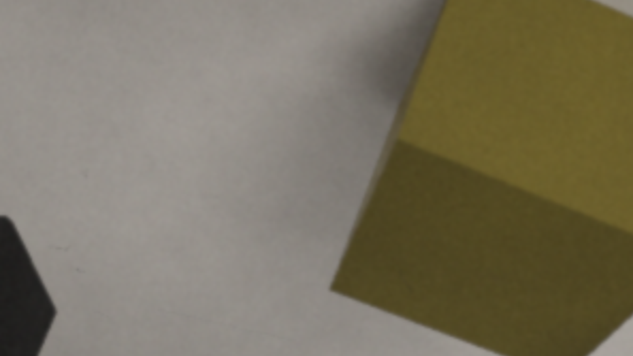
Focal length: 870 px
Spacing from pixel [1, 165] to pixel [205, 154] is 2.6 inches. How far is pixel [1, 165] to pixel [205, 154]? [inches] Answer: 2.6 inches
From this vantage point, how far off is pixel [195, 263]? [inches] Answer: 10.1 inches
